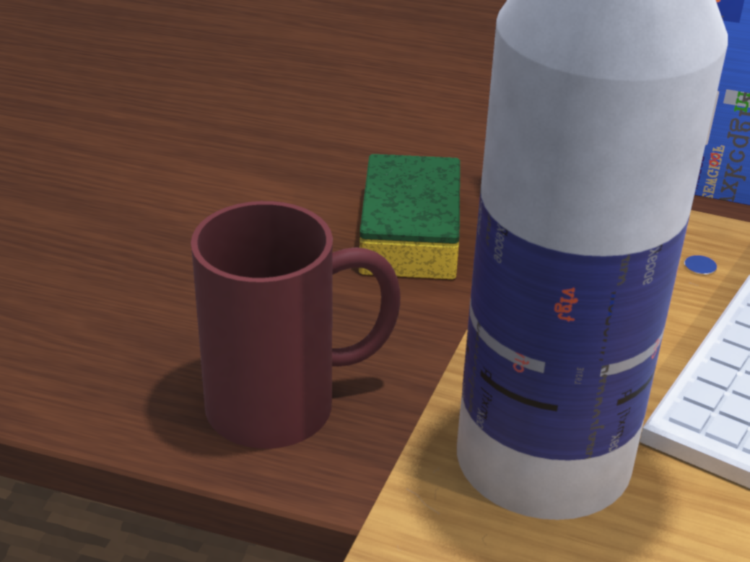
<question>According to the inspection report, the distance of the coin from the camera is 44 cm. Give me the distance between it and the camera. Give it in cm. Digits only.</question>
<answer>44</answer>
